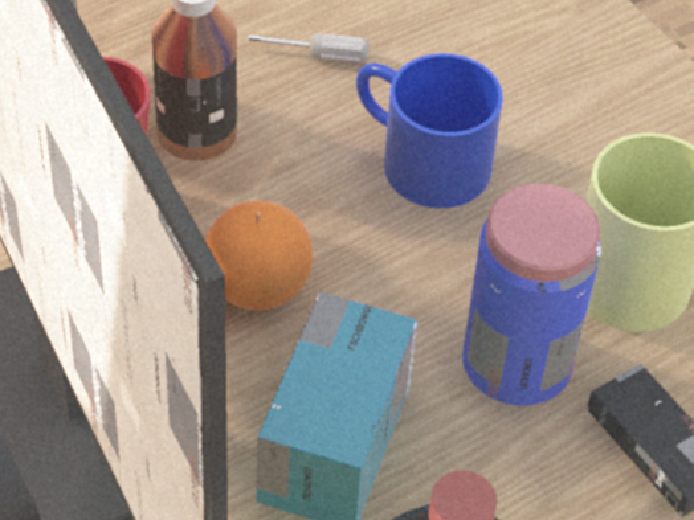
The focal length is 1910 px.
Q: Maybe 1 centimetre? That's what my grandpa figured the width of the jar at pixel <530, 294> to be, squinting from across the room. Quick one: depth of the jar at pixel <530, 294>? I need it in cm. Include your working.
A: Actual size: about 7.3 cm
Opposite edges: (473, 283), (587, 306)
Size in pixels = sqrt((587 - 473)^2 + (306 - 283)^2) = 116 px
Distance from the camera = focal length * actual size / size in pixels = 1910 * 7.3 / 116 = 120.2 cm
